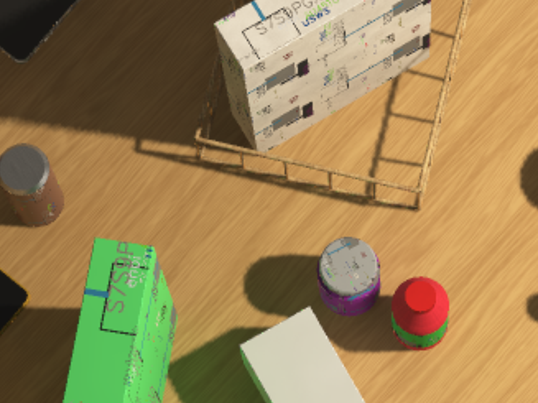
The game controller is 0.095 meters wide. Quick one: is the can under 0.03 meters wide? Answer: No
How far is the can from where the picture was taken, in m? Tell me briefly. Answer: It's 2.72 meters away.
